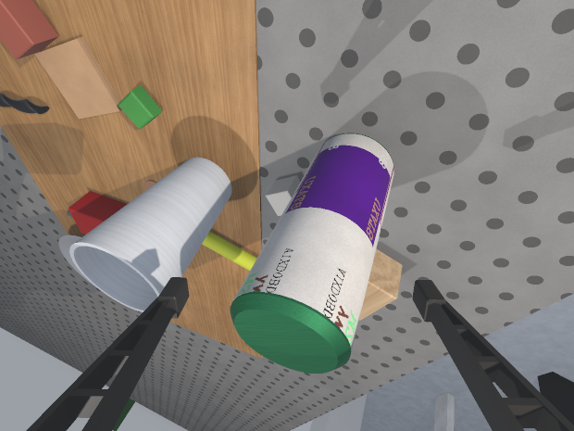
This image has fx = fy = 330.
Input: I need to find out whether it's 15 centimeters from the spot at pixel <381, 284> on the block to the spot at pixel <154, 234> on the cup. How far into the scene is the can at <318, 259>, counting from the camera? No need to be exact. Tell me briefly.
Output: It's roughly 13 centimeters from the lens.
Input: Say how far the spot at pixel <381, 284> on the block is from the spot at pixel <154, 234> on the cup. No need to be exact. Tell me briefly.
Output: approx 16 centimeters
